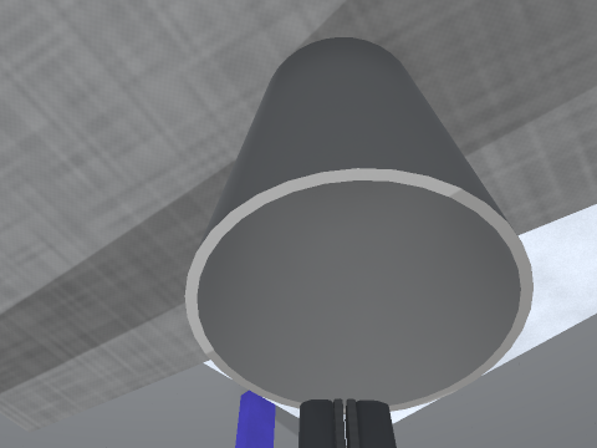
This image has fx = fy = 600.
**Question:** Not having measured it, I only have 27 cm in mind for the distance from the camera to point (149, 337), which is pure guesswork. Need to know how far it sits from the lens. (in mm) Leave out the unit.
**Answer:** 324

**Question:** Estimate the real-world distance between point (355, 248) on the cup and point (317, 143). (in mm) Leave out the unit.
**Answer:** 88

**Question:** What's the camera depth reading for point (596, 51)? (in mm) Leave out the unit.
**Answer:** 223

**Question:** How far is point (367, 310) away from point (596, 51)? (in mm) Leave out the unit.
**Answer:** 129

